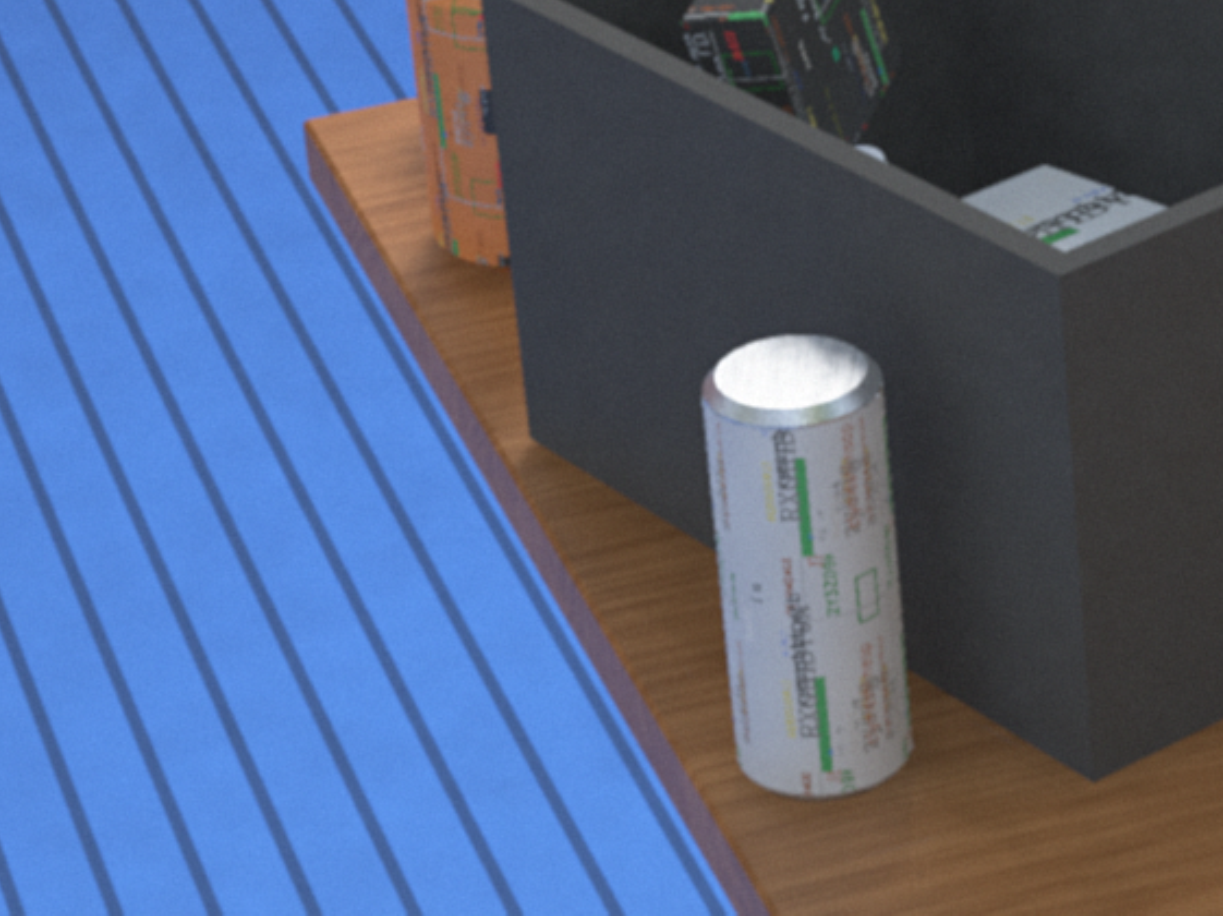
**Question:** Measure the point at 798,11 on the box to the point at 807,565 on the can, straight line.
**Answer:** They're about 0.23 meters apart.

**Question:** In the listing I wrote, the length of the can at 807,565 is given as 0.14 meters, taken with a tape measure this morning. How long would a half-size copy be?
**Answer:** That would be 0.07 meters.

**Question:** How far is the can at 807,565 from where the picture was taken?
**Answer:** Depth: 1.59 meters.

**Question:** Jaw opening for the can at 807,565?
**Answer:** 0.05 meters wide.

